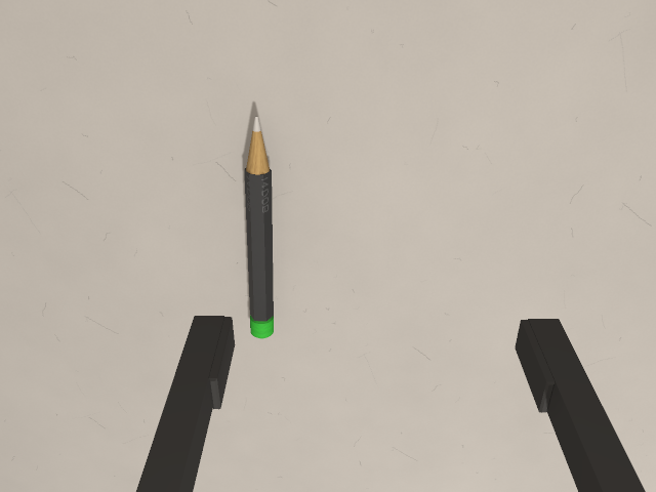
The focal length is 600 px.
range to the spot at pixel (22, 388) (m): 0.31
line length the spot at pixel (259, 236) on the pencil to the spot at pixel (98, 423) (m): 0.16
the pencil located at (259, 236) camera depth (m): 0.24
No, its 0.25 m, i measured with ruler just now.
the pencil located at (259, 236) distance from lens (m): 0.25
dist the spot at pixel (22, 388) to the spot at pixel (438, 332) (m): 0.22
